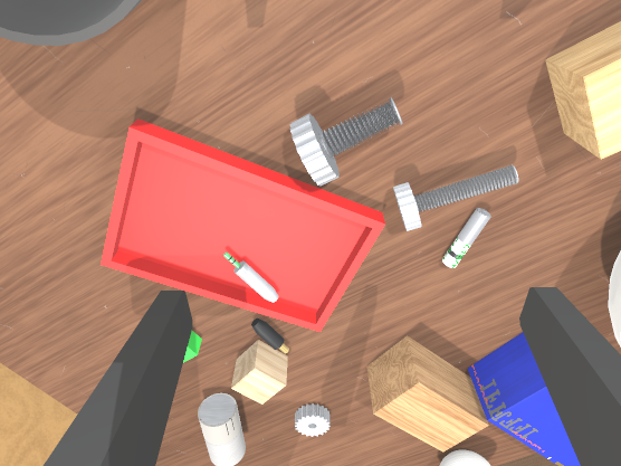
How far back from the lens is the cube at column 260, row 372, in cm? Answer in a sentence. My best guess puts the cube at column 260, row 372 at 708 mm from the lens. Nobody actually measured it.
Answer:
The camera sees the cube at column 260, row 372 at a depth of 32.7 centimetres.
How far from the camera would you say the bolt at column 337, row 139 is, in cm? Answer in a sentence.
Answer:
In camera coordinates, the bolt at column 337, row 139 has a depth of 23.5 centimetres.
